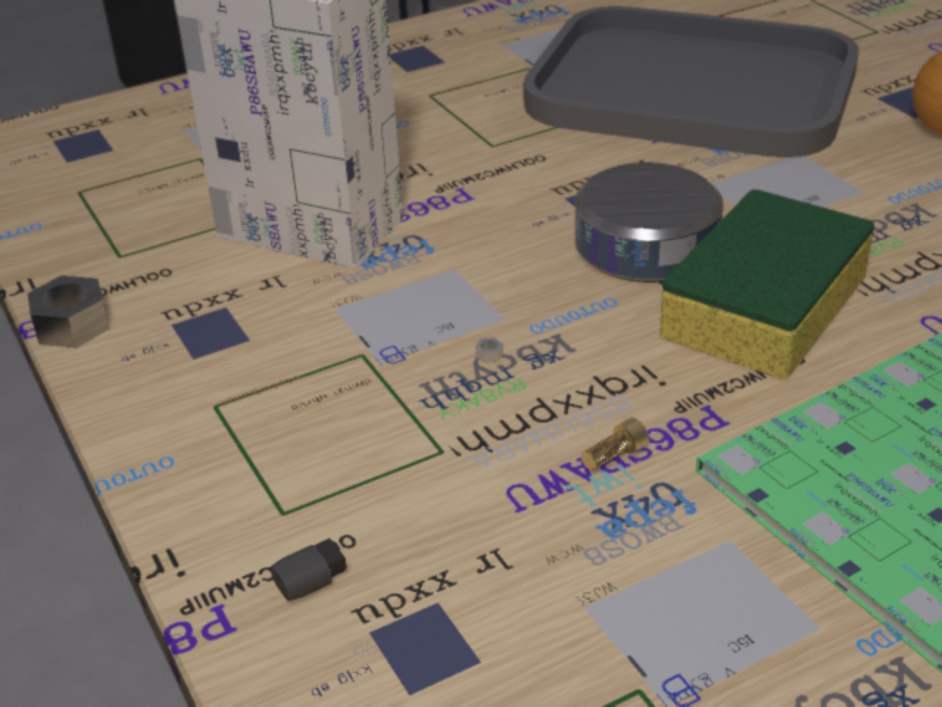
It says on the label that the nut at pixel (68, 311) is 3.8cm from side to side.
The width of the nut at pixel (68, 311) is 3.8cm.
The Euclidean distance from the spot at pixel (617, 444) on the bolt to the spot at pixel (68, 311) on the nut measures 30.9cm.
